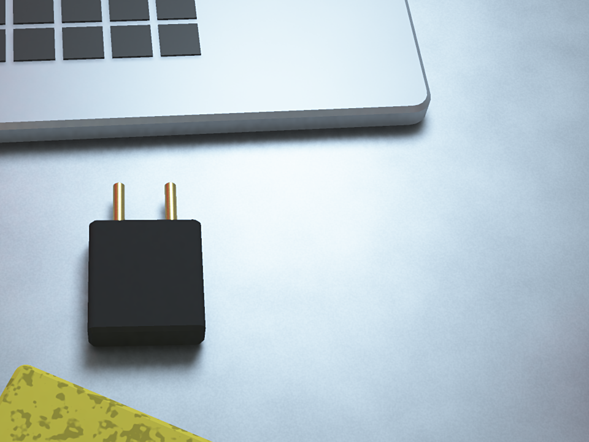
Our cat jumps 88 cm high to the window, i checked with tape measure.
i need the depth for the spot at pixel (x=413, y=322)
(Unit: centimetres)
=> Approx. 42 cm.
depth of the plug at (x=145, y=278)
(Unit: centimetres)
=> Approx. 40 cm.
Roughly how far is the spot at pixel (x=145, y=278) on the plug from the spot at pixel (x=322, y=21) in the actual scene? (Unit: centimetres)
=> Approx. 14 cm.
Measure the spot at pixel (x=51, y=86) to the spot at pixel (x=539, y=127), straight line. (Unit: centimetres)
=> Approx. 20 cm.
